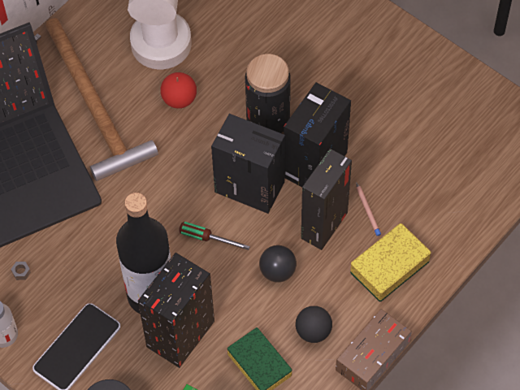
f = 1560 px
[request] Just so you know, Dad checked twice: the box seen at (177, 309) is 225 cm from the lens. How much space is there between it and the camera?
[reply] 225 cm
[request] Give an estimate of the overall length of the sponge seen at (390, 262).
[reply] 11 cm
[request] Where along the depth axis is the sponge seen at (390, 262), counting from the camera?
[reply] 244 cm
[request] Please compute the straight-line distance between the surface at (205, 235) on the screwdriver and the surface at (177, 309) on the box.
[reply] 25 cm
